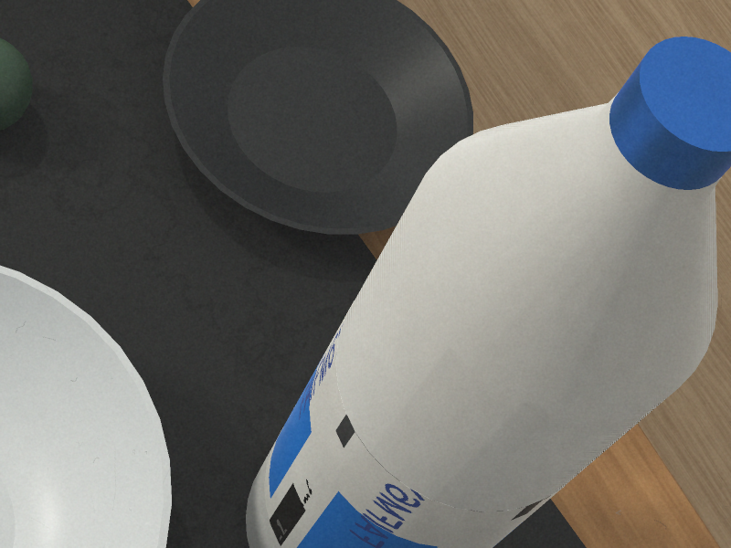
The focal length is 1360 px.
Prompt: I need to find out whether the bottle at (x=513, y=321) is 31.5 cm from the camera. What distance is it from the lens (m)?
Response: 0.329

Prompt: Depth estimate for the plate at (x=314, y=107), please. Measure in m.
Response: 0.647

